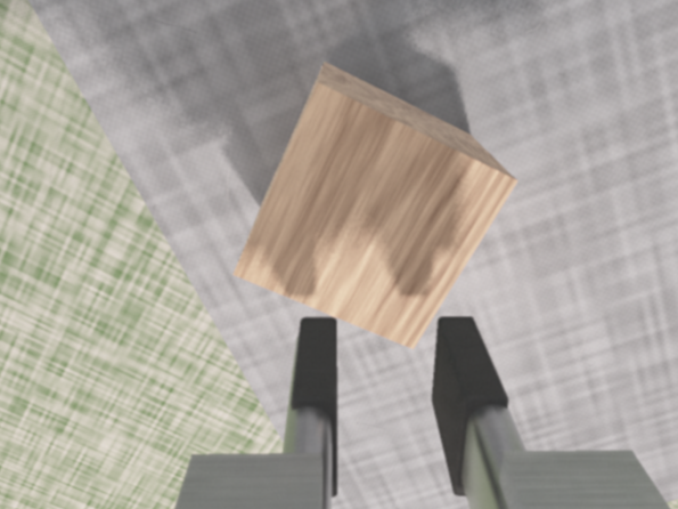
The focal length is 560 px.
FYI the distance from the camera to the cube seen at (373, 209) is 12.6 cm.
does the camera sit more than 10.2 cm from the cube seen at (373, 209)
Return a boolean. True
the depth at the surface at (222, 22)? ~15.5 cm
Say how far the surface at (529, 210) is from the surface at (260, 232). ~9.2 cm
